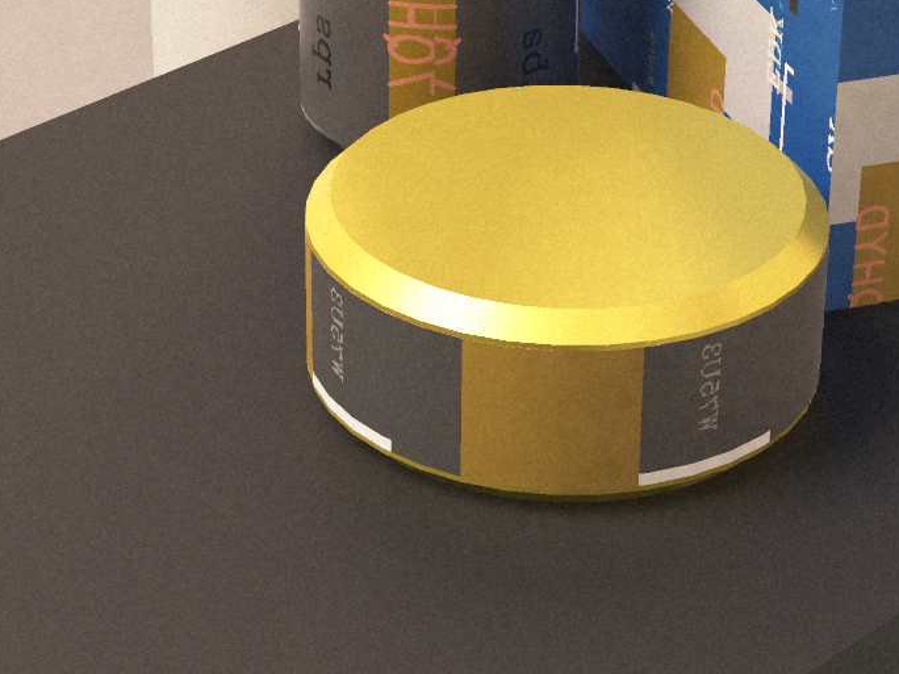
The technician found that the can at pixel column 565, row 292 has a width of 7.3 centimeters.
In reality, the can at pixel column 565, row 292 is 7.3 centimeters wide.
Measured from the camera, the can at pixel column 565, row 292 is 45.2 centimeters away.
